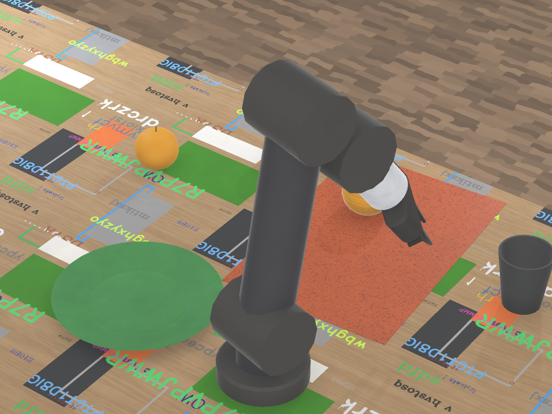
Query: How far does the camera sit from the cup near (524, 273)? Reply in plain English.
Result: The cup near (524, 273) has a depth from the camera of 2.5 m.
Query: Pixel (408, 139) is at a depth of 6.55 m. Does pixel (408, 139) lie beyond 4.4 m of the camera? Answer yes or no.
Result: yes
